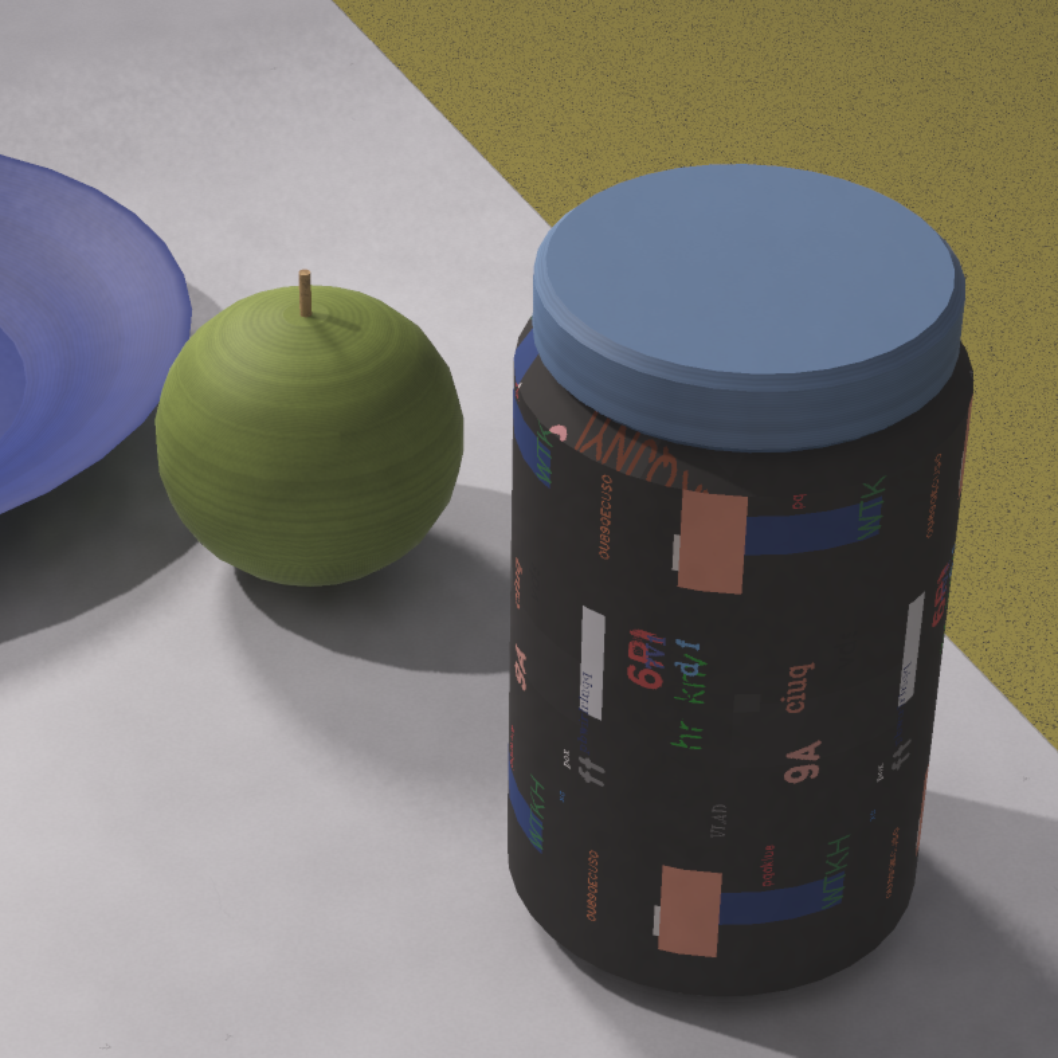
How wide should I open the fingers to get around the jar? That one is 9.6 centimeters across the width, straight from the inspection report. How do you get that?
Real span: about 9.6 cm (your figure)
So the width is 9.6 cm.
